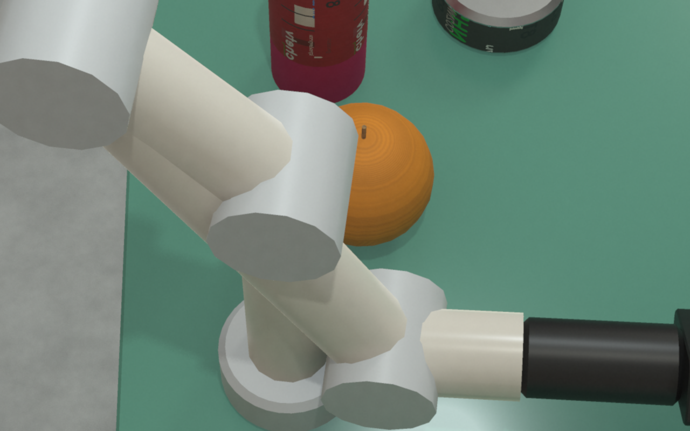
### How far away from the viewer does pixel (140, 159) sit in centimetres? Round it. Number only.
58

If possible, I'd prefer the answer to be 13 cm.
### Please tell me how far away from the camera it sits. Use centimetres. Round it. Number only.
58

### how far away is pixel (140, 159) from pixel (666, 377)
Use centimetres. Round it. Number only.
29

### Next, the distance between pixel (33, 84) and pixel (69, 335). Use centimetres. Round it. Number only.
106

